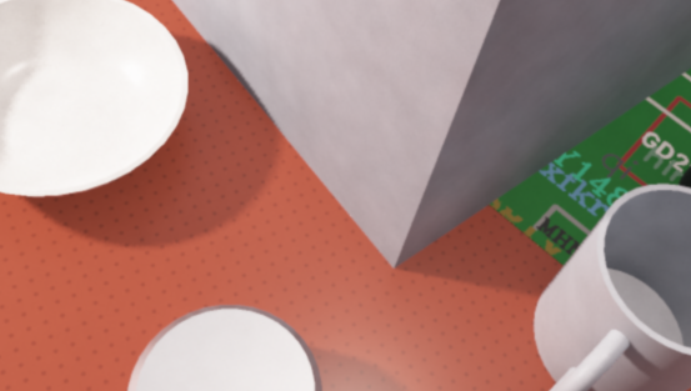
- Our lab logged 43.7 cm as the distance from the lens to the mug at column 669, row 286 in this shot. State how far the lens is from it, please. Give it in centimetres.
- 43.7 cm
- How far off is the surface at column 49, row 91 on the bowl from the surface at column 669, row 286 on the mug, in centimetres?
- roughly 36.1 cm
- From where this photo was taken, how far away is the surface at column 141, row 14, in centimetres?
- roughly 46.8 cm
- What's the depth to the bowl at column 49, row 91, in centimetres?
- roughly 46.8 cm
